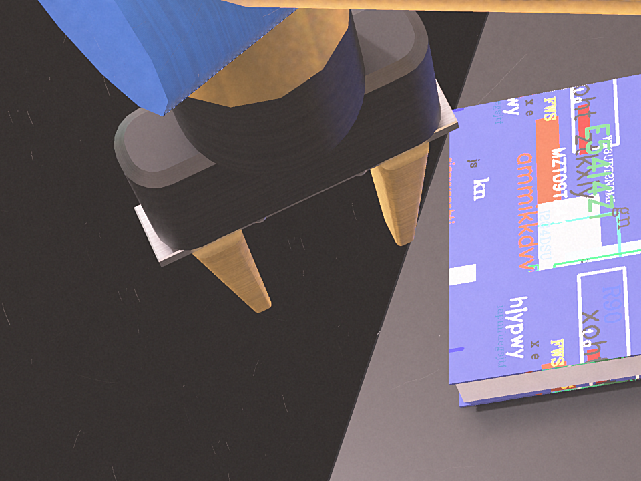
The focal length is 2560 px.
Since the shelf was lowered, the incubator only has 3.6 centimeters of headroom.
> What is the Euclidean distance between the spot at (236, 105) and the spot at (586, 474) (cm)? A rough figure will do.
39 centimeters or so.
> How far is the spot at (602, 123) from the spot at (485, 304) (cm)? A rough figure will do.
10 centimeters or so.
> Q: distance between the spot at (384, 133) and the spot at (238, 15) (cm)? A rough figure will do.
Somewhere around 18 centimeters.
